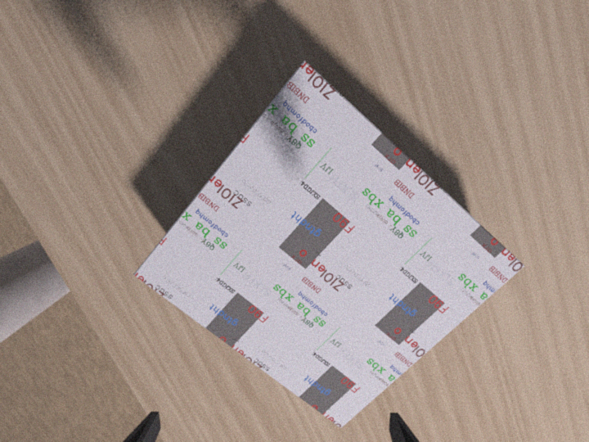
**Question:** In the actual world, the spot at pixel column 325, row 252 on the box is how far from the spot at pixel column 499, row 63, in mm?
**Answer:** ~189 mm

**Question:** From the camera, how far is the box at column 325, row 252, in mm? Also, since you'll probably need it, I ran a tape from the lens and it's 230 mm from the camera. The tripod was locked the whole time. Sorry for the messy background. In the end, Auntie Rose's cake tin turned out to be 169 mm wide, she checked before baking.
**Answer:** 230 mm

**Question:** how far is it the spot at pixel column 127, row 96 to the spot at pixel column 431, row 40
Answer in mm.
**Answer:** ~226 mm

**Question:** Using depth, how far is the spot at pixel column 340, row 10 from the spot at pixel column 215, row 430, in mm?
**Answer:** ~381 mm

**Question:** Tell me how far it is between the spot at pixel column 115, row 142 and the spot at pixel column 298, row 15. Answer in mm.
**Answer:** ~166 mm

